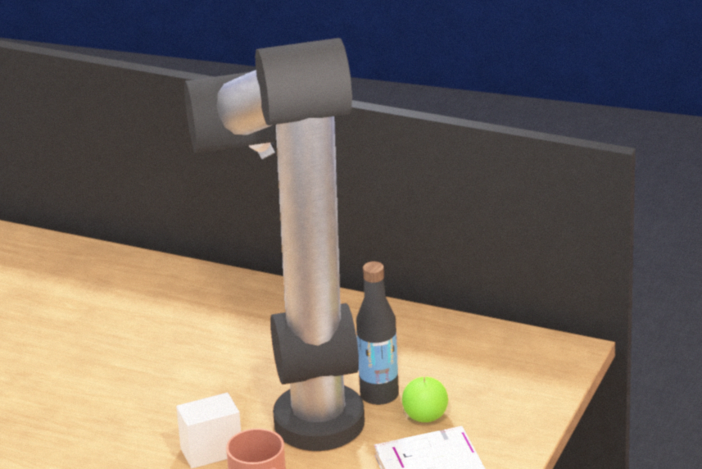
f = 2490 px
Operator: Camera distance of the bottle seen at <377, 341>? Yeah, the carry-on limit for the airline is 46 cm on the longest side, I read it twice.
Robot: Approx. 371 cm.
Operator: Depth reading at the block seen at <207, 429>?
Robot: Approx. 364 cm.
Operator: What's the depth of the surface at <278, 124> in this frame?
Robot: Approx. 338 cm.
